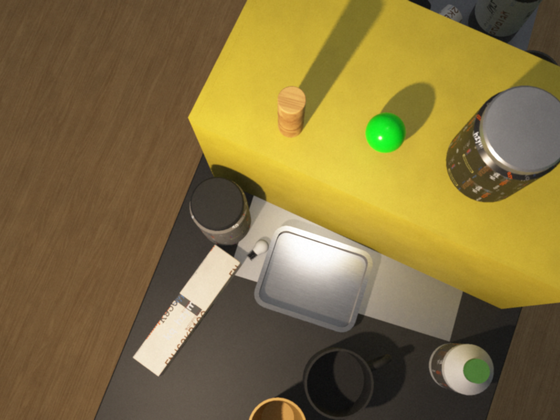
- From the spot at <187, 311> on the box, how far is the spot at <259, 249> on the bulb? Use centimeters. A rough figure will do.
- 13 cm
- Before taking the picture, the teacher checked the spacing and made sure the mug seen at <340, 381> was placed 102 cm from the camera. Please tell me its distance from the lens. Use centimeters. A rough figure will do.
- 102 cm
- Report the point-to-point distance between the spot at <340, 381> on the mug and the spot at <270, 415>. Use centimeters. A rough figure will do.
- 11 cm
